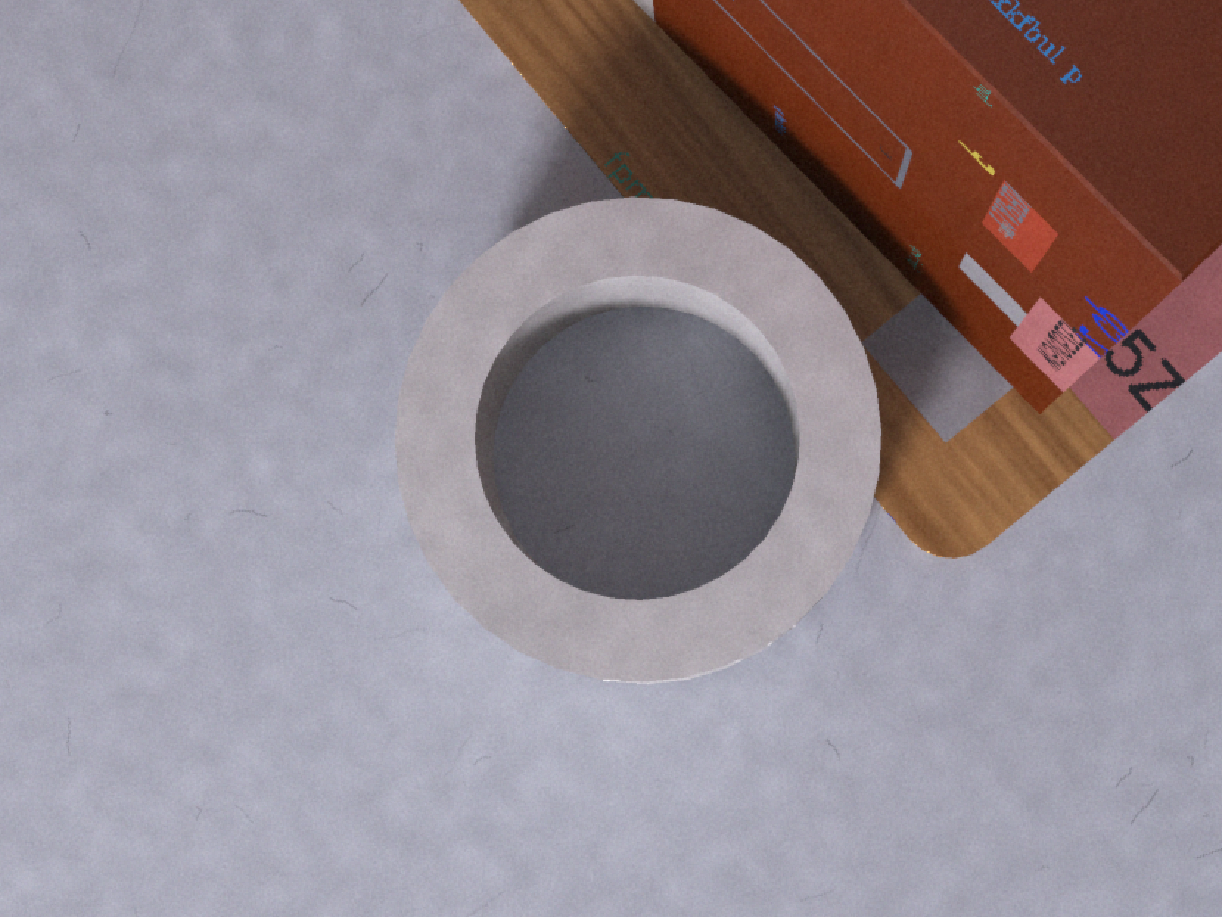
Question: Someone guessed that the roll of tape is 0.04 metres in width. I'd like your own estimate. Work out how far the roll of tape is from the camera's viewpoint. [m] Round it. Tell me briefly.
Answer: About 0.6 metres from the camera.

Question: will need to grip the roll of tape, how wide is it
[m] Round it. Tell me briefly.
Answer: It's about 0.11 metres across.

